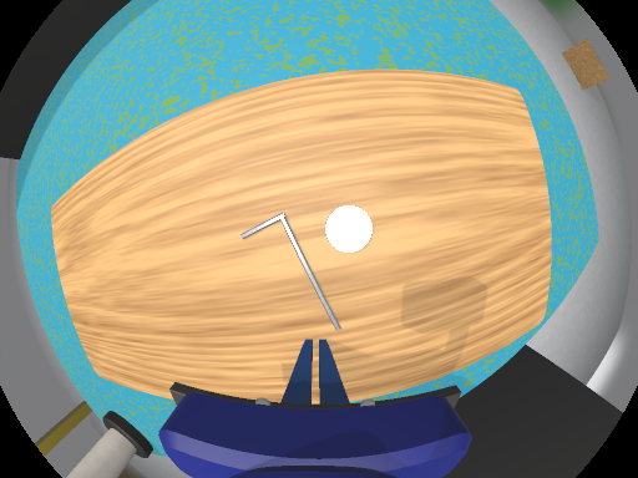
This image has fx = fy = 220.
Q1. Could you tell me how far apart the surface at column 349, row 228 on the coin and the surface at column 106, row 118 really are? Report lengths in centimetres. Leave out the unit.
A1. 22.9

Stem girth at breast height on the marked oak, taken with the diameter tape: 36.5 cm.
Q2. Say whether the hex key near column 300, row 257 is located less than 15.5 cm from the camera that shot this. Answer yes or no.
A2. Yes.

